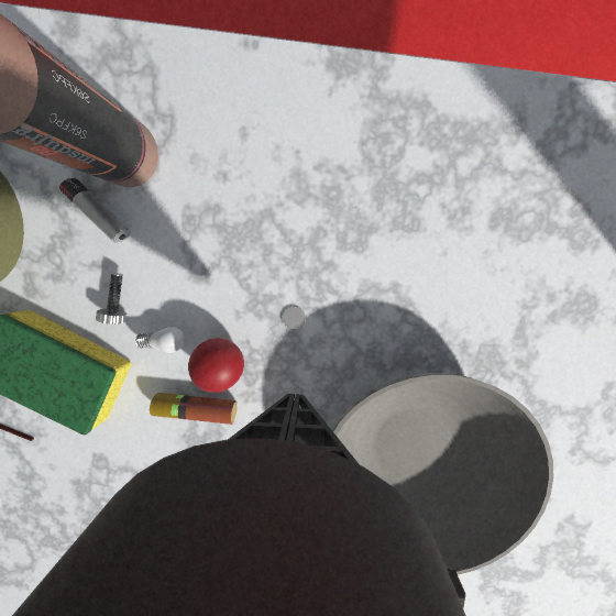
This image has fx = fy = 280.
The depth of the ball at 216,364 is 18.8 centimeters.
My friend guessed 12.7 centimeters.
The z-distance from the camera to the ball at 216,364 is 18.8 centimeters.
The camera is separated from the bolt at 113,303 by 21 centimeters.
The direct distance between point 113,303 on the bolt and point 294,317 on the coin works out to 13.7 centimeters.
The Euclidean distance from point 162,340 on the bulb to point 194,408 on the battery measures 5.9 centimeters.
